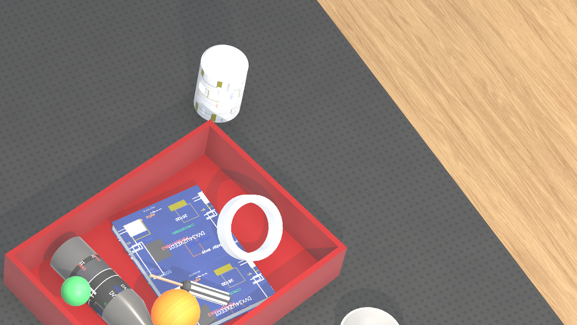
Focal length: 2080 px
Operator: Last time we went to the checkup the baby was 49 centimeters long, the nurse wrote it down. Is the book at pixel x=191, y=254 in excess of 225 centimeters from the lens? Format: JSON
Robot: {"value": true}
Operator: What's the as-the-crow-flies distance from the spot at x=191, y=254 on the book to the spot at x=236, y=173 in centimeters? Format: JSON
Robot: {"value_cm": 17}
